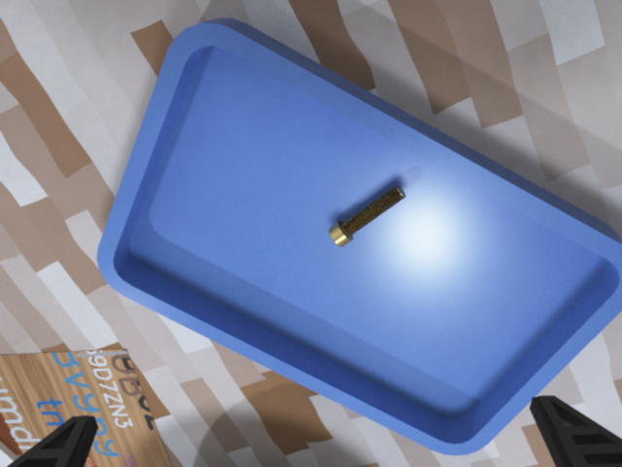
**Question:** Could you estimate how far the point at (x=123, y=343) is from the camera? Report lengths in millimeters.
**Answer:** Approximately 269 millimeters.

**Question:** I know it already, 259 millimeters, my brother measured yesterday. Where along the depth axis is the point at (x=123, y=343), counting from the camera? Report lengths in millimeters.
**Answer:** 259 millimeters.

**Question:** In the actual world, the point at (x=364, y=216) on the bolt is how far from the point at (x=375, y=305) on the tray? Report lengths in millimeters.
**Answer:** Approximately 44 millimeters.

